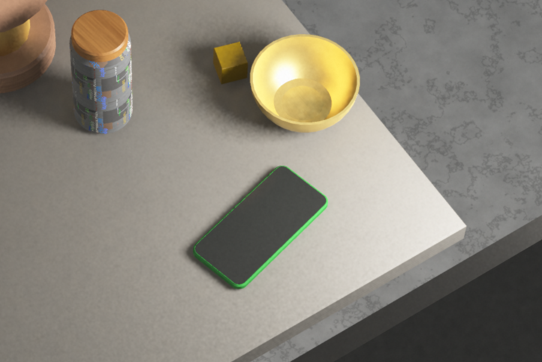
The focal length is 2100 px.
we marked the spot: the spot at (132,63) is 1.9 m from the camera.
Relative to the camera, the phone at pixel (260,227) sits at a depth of 1.81 m.
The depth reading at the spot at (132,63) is 1.9 m.
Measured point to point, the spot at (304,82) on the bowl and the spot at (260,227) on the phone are 0.16 m apart.
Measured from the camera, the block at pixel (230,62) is 1.87 m away.
